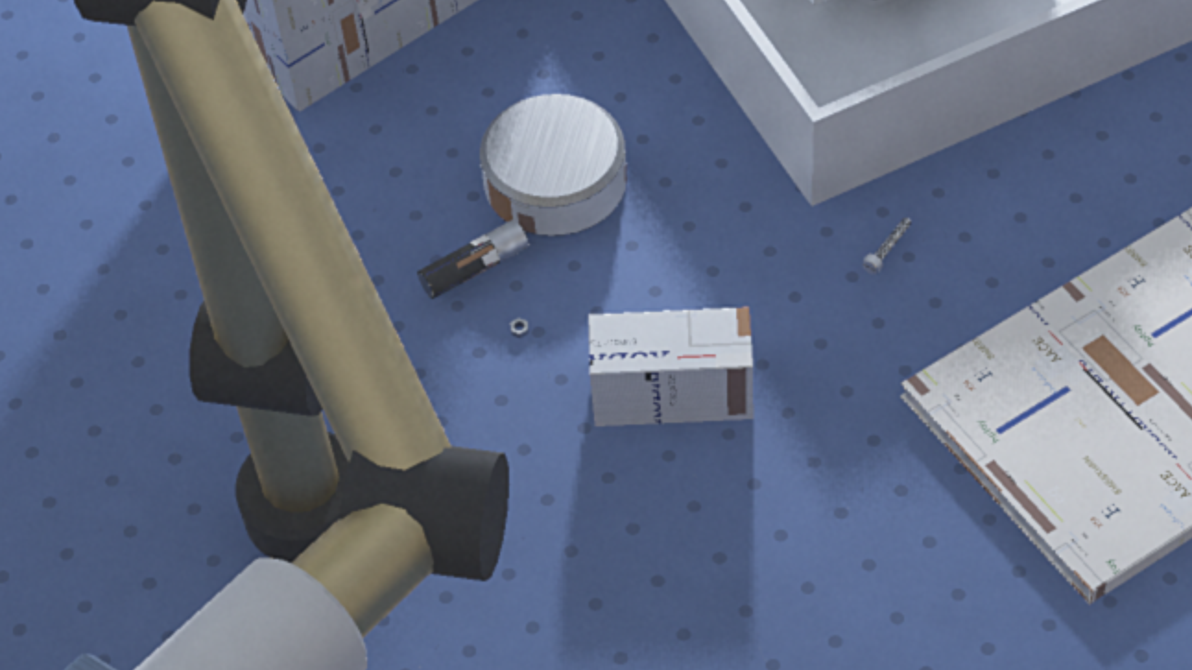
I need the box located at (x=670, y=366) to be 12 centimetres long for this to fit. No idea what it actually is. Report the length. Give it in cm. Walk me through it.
Depth ≈ 138.9 cm
Endpoints: (591, 370), (752, 363)
Size in the image = √((752 − 591)² + (370 − 363)²) = 161 px
Focal length ≈ 2550 px
Real size = depth × size in the image / focal length = 138.9 × 161 / 2550 = 8.8 cm
